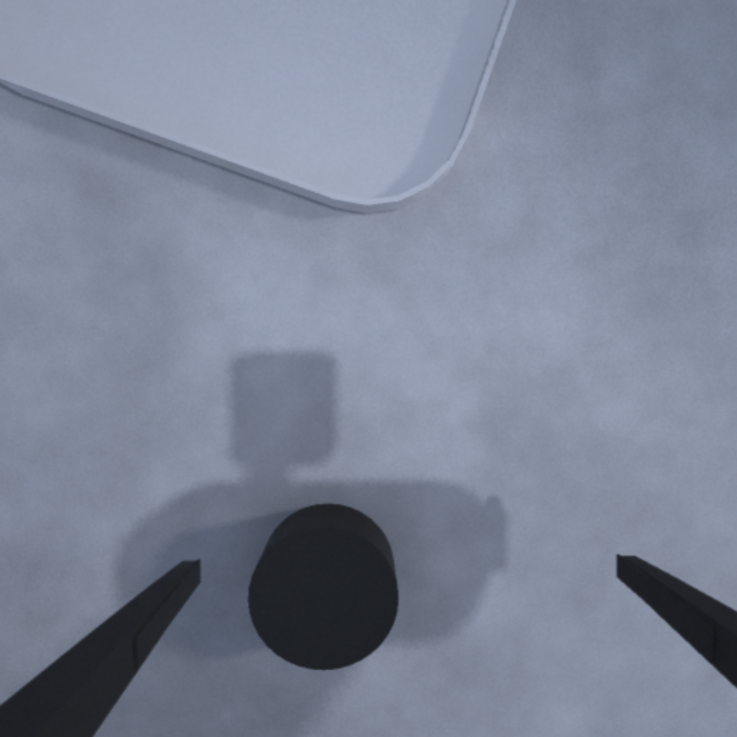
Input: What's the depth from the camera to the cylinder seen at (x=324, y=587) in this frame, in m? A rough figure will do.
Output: 0.16 metres
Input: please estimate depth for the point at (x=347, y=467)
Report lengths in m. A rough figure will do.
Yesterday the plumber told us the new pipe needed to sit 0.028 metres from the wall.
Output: 0.18 metres
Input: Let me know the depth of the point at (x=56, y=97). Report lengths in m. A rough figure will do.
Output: 0.16 metres
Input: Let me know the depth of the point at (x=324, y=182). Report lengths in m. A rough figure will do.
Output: 0.17 metres
